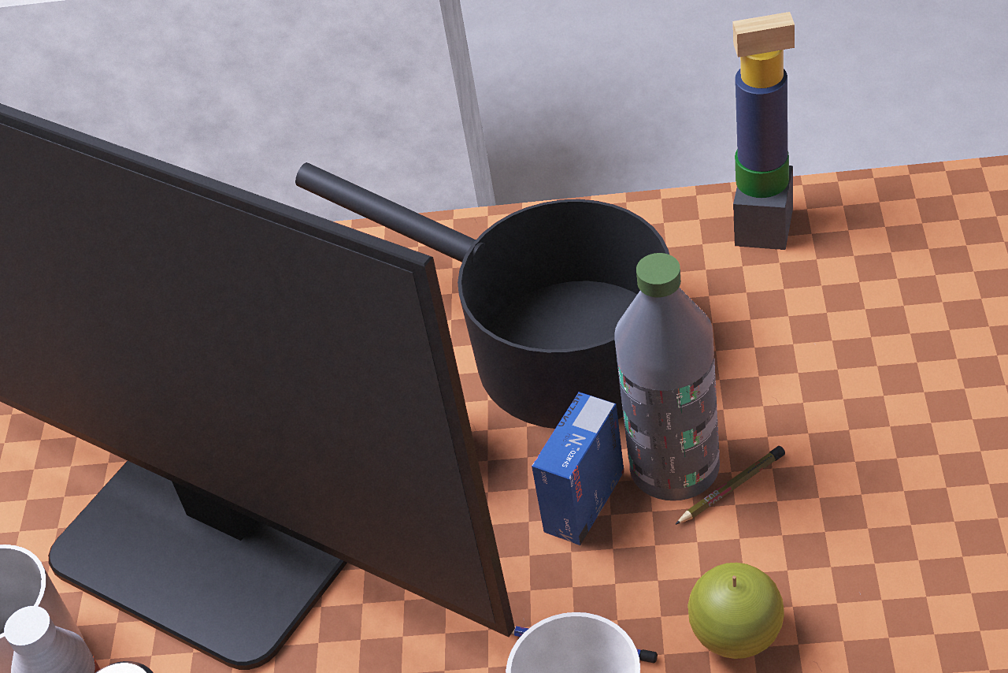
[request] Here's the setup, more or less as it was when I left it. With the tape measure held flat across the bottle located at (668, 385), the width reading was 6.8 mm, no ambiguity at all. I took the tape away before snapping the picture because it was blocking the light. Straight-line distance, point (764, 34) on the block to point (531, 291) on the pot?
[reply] 29.9 cm
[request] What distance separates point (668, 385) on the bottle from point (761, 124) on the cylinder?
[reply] 28.9 cm
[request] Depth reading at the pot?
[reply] 144.6 cm
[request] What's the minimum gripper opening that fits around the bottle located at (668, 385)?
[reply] 6.8 mm can't be right. It looks like about 6.8 cm.
